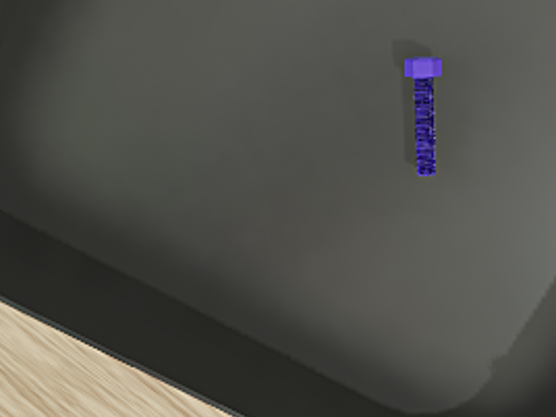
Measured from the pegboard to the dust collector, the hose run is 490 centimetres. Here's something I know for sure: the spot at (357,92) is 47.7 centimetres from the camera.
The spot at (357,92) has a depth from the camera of 47.7 centimetres.
